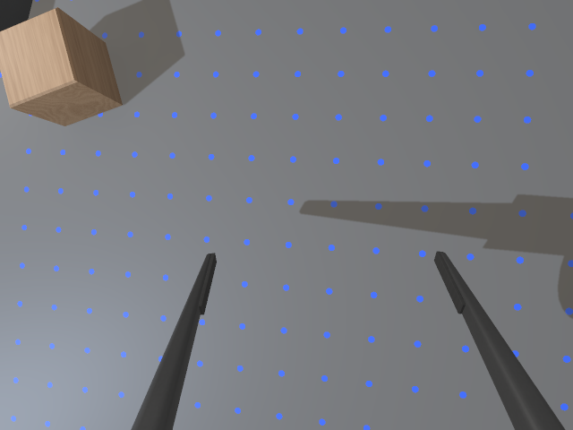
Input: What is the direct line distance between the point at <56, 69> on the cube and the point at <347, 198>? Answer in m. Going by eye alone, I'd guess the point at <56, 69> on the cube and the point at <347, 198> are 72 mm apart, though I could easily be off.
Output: They're about 0.159 m apart.
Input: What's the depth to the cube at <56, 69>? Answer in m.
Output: I'd say 0.18 m.
